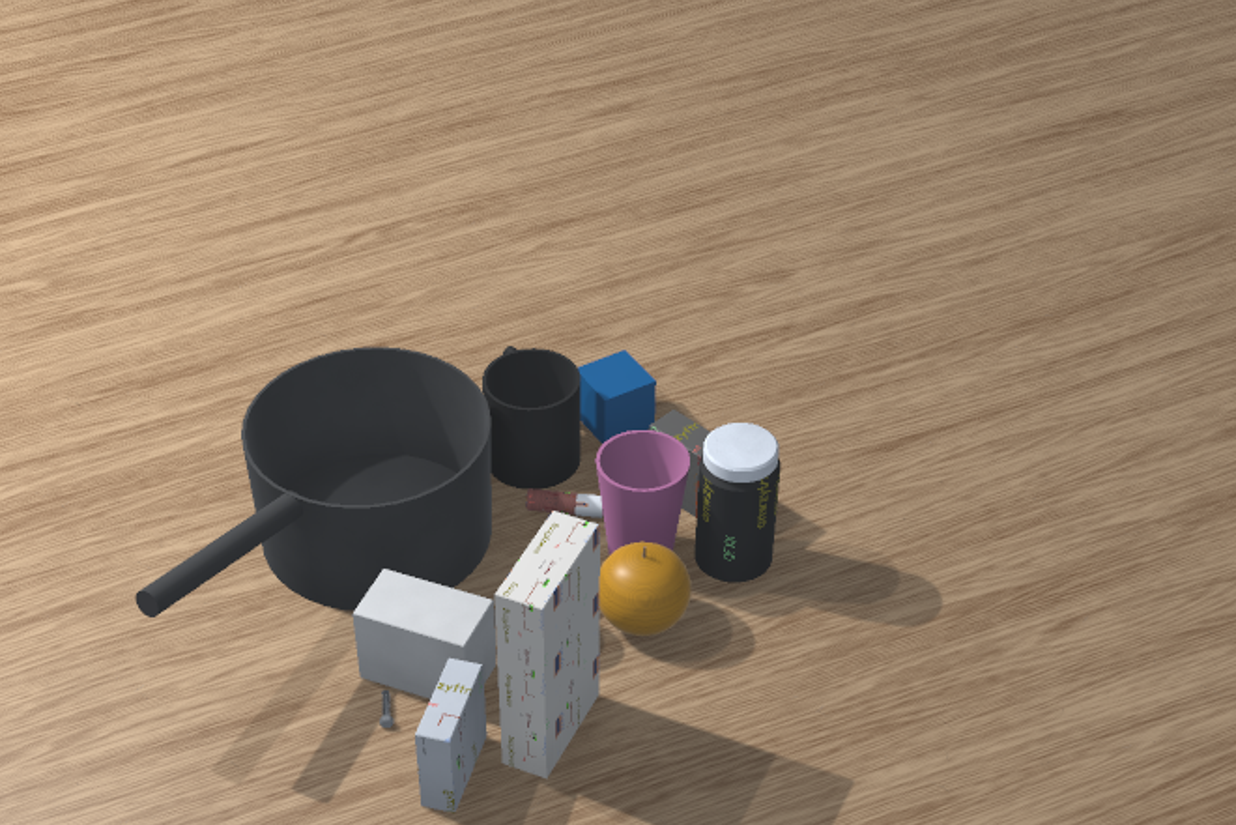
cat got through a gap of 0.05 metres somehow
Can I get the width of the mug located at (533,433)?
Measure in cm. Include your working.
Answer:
Distance from the camera ~ 170.5 cm
Edge pixels: (490, 418), (580, 418)
Apparent size = 580 - 490 = 90 px
Focal length ~ 2050 px
Physical size = distance from the camera * apparent size / focal length = 170.5 * 90 / 2050 = 7.5 cm
